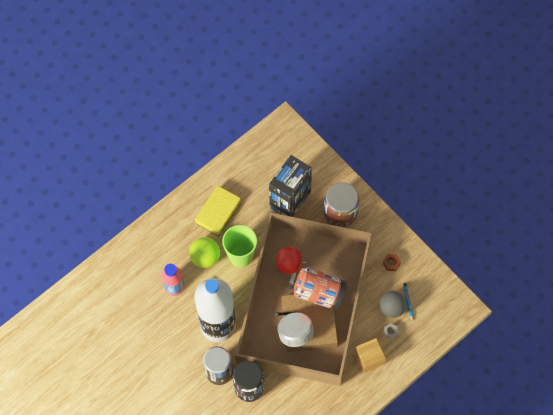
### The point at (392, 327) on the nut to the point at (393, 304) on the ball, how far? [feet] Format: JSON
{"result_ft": 0.2}

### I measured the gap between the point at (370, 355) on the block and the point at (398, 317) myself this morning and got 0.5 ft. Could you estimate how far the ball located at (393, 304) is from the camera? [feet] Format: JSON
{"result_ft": 10.9}

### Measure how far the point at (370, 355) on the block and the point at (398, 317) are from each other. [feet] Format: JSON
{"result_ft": 0.5}

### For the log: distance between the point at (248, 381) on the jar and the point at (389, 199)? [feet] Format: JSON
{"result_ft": 4.3}

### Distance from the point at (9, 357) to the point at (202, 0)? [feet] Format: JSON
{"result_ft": 5.7}

